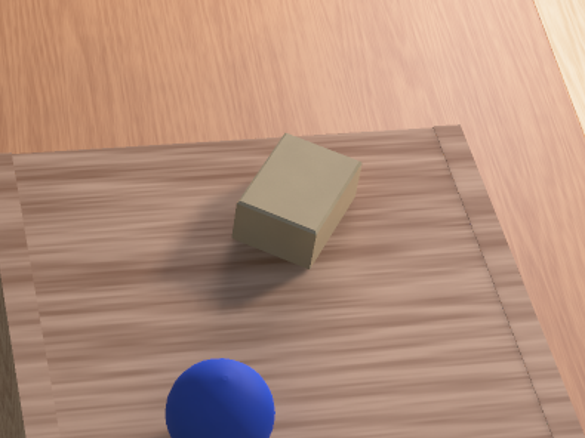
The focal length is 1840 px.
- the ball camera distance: 0.799 metres
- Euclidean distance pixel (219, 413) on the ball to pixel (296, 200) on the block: 0.158 metres
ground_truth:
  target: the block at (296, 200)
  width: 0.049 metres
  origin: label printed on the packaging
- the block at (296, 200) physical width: 0.049 metres
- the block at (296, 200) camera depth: 0.915 metres
